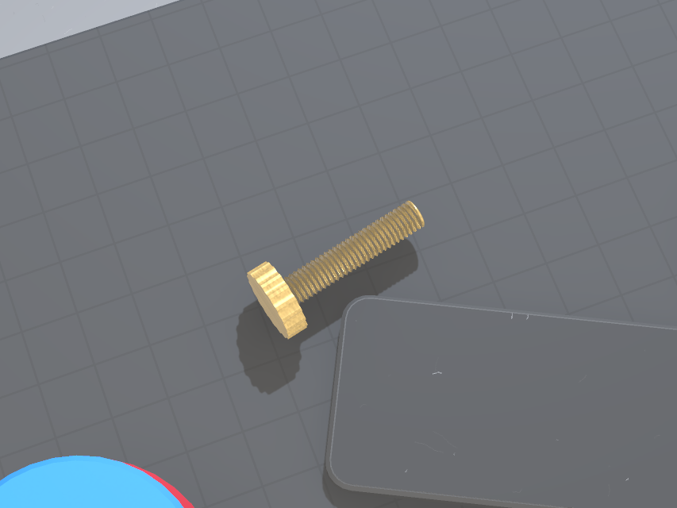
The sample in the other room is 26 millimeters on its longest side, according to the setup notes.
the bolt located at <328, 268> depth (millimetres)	595
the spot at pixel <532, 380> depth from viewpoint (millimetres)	592
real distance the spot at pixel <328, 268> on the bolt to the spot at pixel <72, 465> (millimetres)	149
